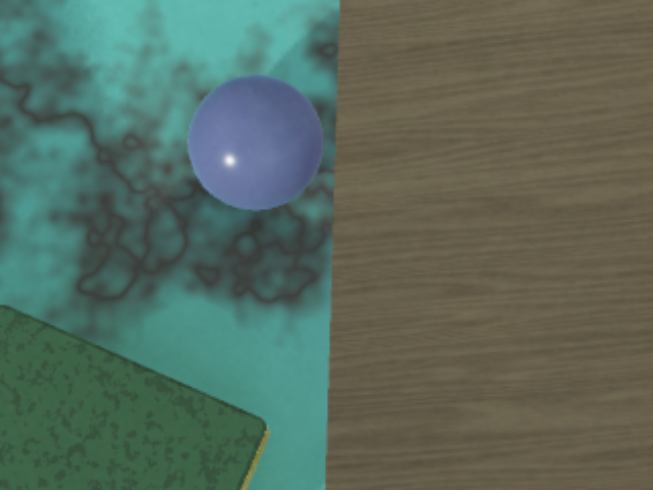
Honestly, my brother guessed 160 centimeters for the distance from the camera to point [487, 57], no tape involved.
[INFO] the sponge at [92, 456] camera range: 33.3 centimeters.
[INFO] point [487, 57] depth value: 126.9 centimeters.
